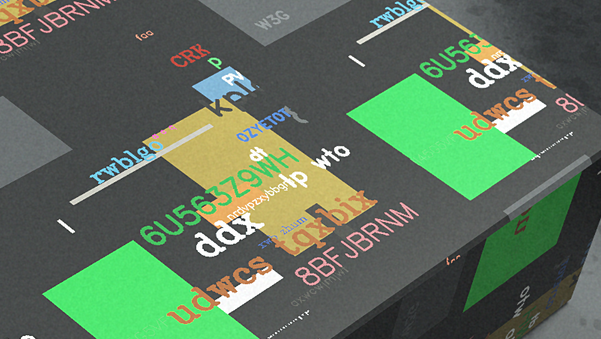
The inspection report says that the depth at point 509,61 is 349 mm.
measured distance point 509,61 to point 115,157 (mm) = 78
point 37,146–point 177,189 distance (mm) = 23
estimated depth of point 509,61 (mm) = 349
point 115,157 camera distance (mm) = 311
